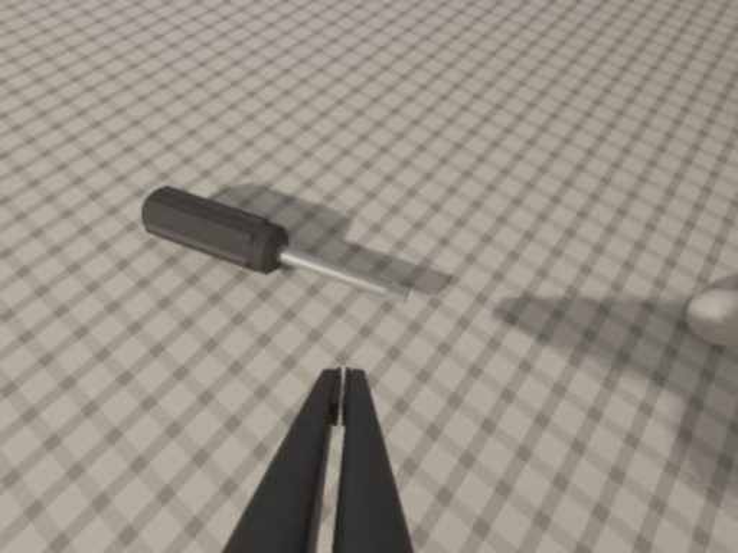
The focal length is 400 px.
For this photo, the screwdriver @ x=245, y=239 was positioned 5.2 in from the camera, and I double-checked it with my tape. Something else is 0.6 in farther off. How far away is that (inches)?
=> 5.8 in
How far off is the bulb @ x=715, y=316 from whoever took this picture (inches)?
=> roughly 5 in
